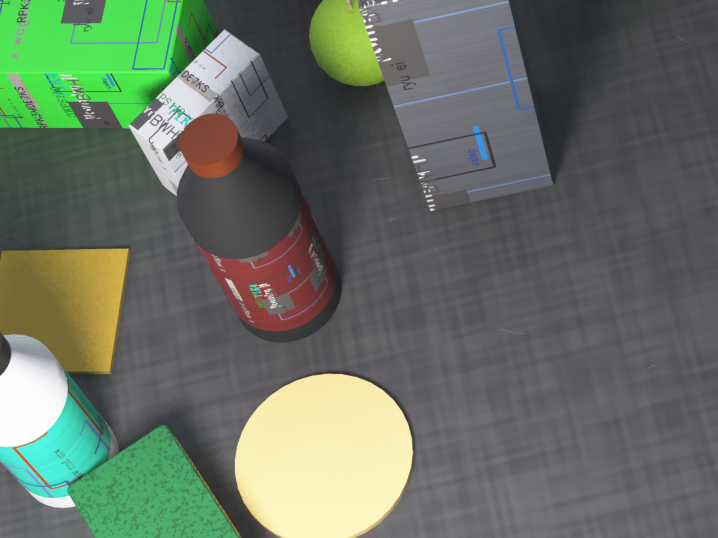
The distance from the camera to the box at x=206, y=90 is 116.2 cm.
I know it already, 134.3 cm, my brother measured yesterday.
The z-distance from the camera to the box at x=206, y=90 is 134.3 cm.
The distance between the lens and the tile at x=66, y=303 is 138.1 cm.
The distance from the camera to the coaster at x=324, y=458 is 129 cm.
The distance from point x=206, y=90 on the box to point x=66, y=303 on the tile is 17.4 cm.
